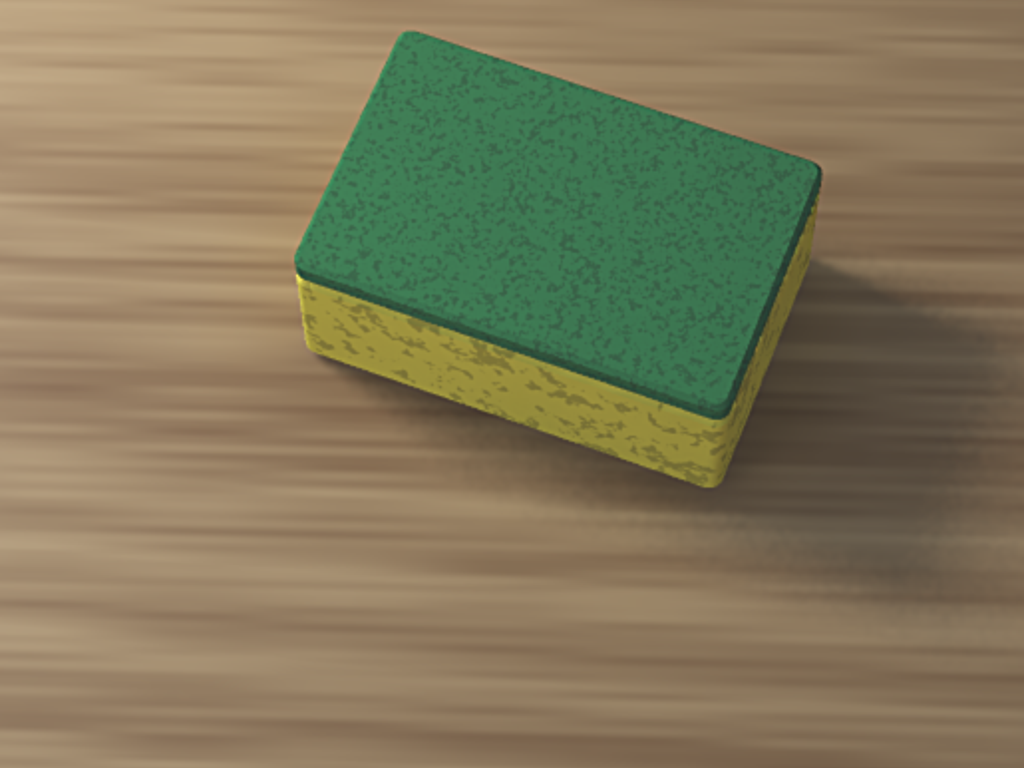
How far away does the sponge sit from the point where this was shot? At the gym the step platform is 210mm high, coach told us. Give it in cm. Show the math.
Real size ≈ 9.0 cm
Opposite edges: (332, 176), (779, 331)
Size in pixels = √((779 - 332)² + (331 - 176)²) = 473 px
Focal length ≈ 3250 px
Depth = focal length · real size / size in pixels = 3250 · 9.0 / 473 = 61.8 cm
